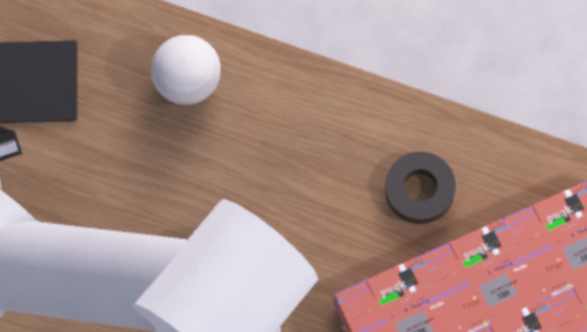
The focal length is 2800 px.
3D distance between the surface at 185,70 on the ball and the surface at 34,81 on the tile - 16 centimeters.
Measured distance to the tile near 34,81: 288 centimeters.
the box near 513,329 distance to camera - 275 centimeters.
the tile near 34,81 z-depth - 288 centimeters.
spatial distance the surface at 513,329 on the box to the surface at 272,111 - 35 centimeters.
